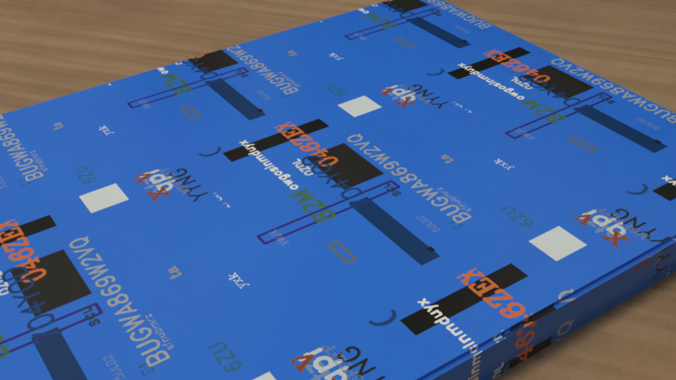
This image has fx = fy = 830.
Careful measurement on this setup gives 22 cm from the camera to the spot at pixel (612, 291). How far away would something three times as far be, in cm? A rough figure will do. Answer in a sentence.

That would be 66 cm.

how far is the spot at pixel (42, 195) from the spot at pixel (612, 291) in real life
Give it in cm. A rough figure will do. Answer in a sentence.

It comes to 17 cm.

